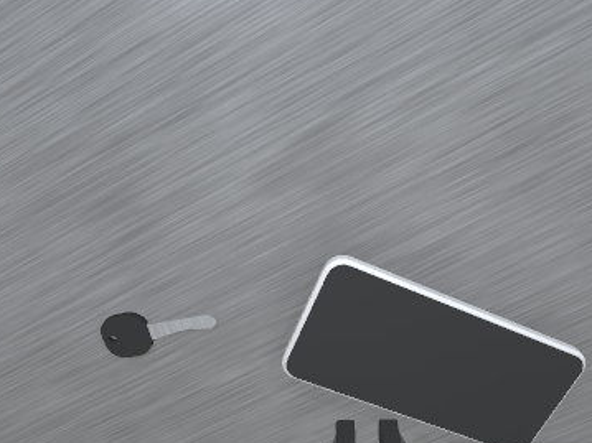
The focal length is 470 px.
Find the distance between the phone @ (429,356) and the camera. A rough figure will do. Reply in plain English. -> The camera is separated from the phone @ (429,356) by 22cm.
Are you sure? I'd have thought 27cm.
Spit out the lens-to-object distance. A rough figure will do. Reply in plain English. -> The phone @ (429,356) has a depth from the camera of 22cm.
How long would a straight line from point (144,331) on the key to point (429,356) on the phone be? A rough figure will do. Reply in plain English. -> The 3D distance between point (144,331) on the key and point (429,356) on the phone comes to 14cm.
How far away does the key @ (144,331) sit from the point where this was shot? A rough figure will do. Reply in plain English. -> The range from the camera to the key @ (144,331) is 23cm.
